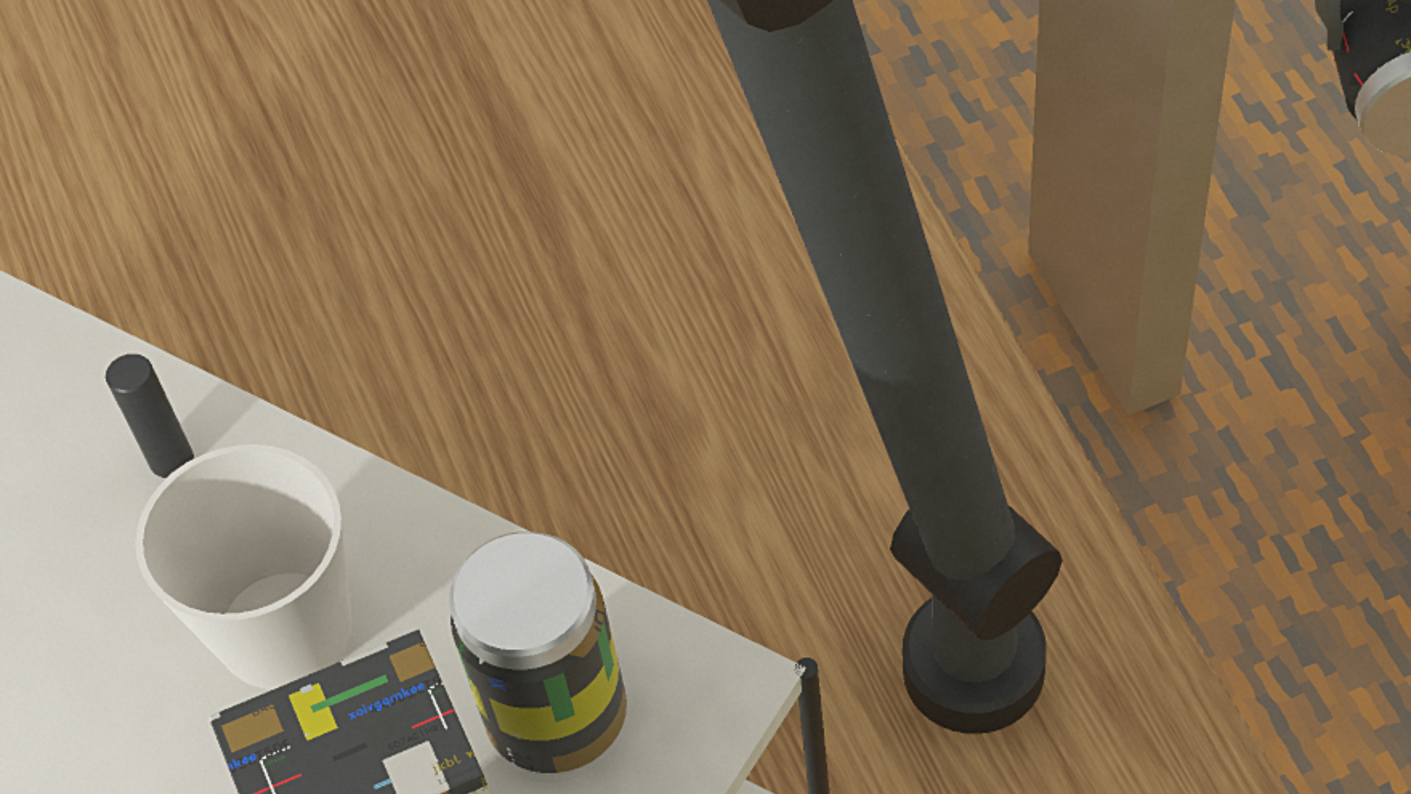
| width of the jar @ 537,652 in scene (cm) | 5.9 |
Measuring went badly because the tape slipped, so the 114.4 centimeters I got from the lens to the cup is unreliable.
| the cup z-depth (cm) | 115.2 |
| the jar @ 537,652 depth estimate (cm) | 102.8 |
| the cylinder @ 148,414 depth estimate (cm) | 114.9 |
